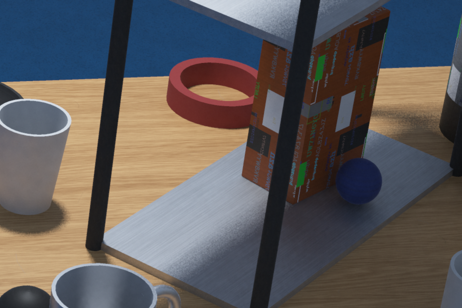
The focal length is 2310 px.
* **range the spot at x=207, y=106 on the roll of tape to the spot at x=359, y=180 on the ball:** 0.19 m
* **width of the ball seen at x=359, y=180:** 0.04 m
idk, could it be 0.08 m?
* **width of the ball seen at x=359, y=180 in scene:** 0.04 m
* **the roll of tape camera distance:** 2.16 m
